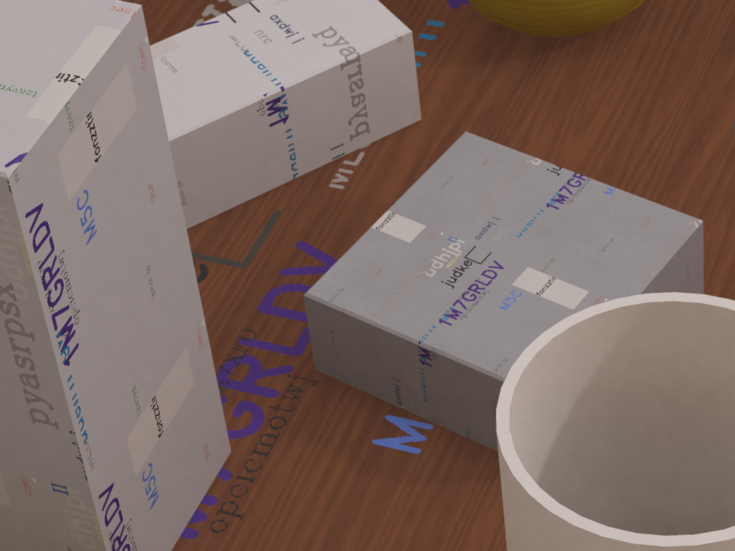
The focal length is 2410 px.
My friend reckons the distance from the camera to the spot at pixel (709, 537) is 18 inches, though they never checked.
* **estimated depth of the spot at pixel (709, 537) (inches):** 20.4
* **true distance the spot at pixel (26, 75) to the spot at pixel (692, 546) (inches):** 7.3
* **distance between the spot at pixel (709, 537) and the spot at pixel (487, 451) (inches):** 6.2
